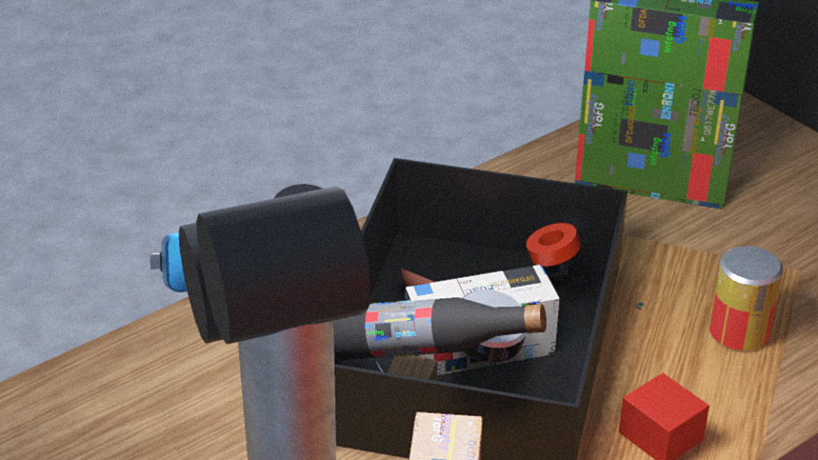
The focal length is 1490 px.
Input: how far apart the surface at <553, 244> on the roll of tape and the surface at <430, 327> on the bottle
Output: 25 cm
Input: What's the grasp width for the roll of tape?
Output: 6 cm
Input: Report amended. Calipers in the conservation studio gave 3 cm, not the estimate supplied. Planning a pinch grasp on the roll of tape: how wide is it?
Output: 3 cm
